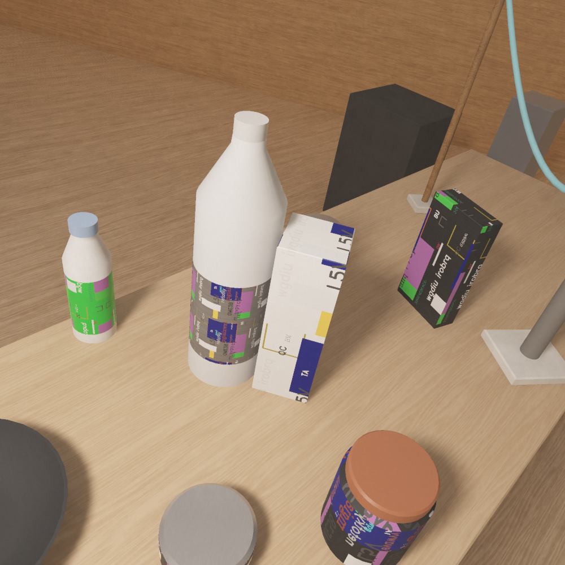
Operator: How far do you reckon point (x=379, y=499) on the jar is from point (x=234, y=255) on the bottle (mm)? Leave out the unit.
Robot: 244
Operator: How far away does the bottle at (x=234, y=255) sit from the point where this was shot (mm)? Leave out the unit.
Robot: 474
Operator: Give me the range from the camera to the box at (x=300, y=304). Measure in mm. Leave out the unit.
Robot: 506
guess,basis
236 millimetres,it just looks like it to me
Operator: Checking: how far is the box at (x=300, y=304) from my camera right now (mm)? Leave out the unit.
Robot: 506
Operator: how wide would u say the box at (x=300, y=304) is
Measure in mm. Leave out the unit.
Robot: 67
